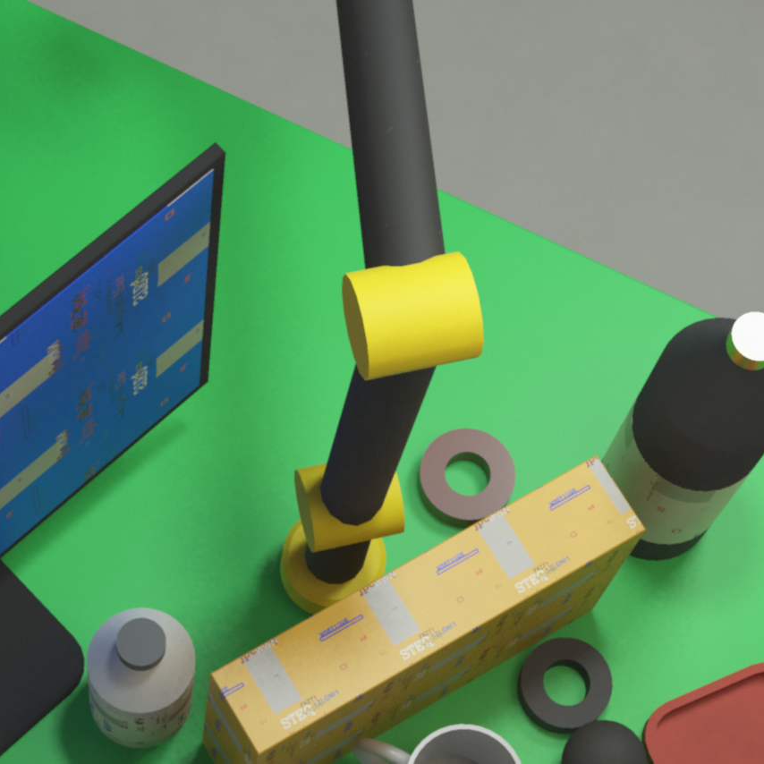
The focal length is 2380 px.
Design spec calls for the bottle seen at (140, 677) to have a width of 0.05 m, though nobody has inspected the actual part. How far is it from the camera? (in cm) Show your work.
Physical span ≈ 6.5 cm
Endpoints: (88, 677), (193, 677)
Span in the image = 193 - 88 = 105 px
Depth = focal length · physical span / span in the image = 2380 · 6.5 / 105 = 147.3 cm
